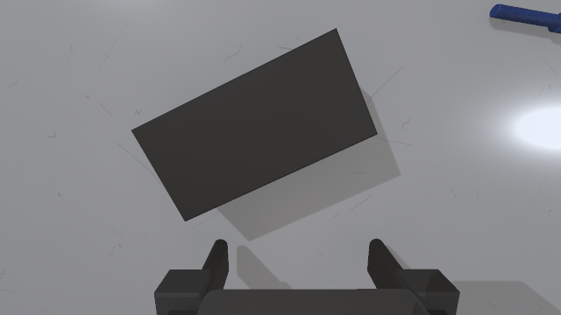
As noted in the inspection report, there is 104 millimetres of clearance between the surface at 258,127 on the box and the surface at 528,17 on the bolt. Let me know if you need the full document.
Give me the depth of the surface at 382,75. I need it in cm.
9.2 centimetres
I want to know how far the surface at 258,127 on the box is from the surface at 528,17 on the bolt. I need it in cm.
10.4 centimetres
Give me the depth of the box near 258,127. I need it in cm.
7.2 centimetres
